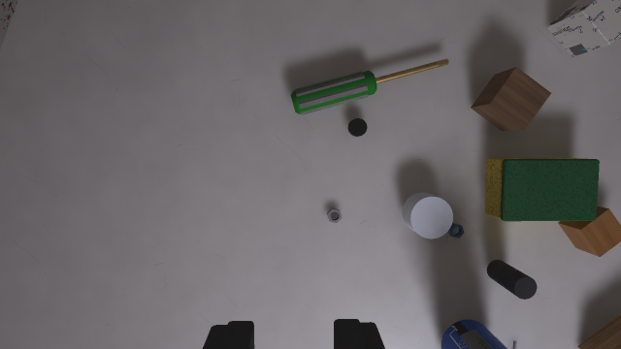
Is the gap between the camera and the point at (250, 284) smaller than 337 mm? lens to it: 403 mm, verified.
Nope.

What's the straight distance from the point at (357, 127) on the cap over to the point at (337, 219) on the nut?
93 mm

